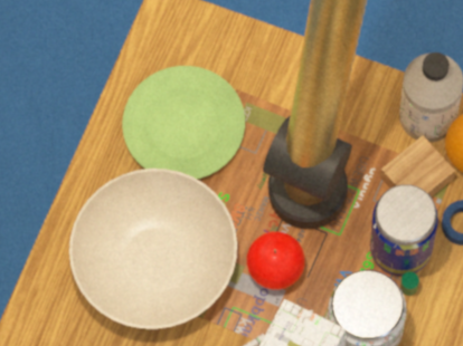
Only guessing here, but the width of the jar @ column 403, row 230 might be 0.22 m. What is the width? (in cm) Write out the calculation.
Depth ≈ 215.3 cm
Opposite edges: (371, 226), (435, 233)
Span in the image = √((435 - 371)² + (233 - 226)²) = 64 px
Focal length ≈ 1930 px
Actual span = depth · span in the image / focal length = 215.3 · 64 / 1930 = 7.1 cm
